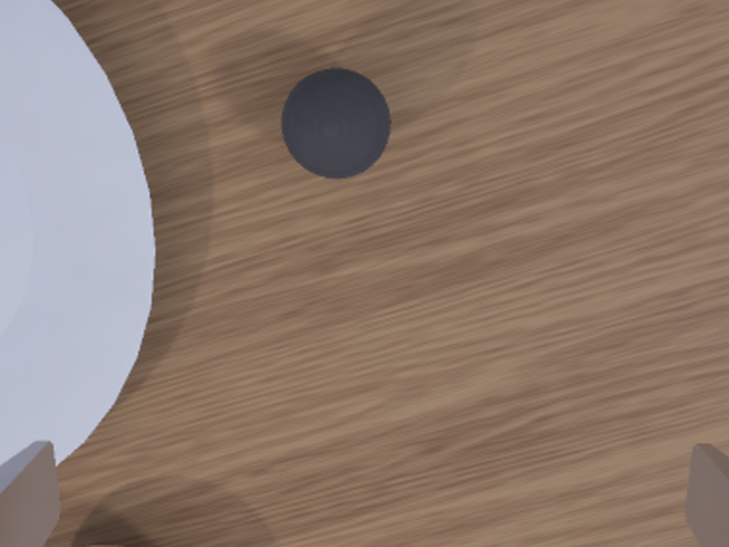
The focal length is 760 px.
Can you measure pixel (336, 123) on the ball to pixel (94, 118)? I get 96 millimeters.
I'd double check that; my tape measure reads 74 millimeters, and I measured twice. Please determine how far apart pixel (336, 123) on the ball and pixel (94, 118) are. From what you told me, 74 millimeters.
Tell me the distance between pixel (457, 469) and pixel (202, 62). Straight line: 156 millimeters.
